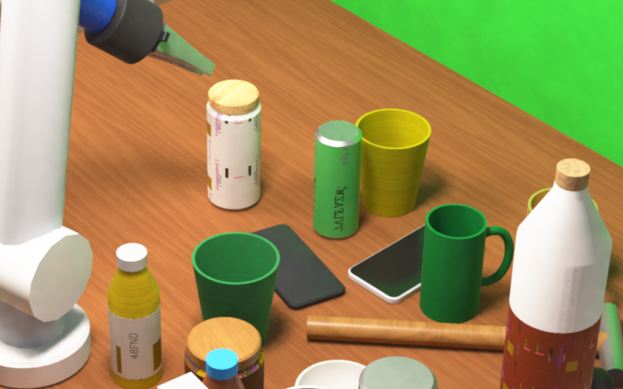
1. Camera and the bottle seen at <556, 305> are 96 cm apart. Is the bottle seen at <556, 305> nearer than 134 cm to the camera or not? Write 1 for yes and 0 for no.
1
